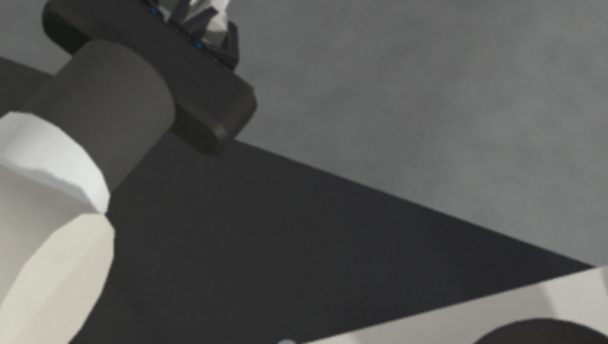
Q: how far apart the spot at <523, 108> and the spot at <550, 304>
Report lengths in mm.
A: 1648 mm.
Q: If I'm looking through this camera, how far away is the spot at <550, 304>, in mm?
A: 811 mm.
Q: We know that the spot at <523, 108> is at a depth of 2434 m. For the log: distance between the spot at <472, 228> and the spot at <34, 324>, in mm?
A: 494 mm.
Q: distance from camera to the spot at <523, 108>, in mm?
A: I think there's been a mix-up: it looks like 2434 mm, not 2434 m.
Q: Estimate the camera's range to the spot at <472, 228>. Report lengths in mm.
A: 1186 mm.
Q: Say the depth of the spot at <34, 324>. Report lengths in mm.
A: 779 mm.
